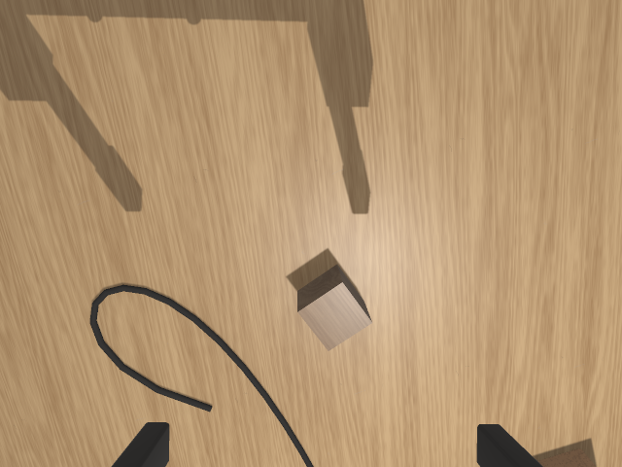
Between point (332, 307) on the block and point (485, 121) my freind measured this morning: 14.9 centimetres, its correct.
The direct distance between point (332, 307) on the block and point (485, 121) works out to 14.9 centimetres.
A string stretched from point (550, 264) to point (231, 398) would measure 24.3 centimetres.
